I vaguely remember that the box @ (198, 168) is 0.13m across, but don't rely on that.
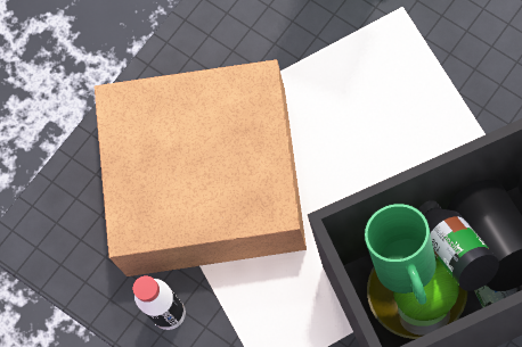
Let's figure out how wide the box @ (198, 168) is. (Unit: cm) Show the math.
Depth ≈ 143.8 cm
Opposite edges: (103, 182), (293, 155)
Size in the image = √((293 - 103)² + (182 - 155)²) = 192 px
Focal length ≈ 1110 px
Actual size = depth × size in the image / focal length = 143.8 × 192 / 1110 = 24.9 cm
